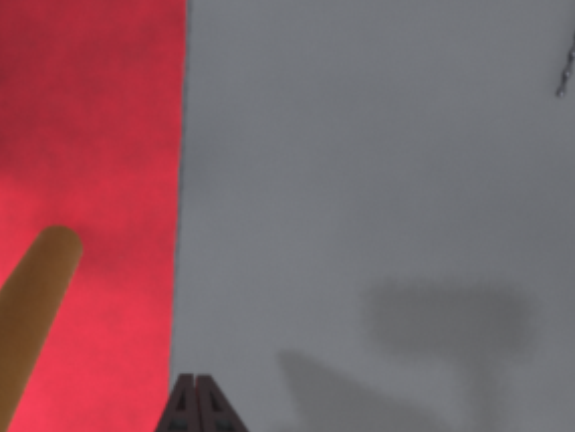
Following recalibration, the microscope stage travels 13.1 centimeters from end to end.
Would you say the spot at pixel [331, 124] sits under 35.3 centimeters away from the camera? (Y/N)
Y
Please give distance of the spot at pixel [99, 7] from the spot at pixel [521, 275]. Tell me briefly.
Around 74.8 centimeters.
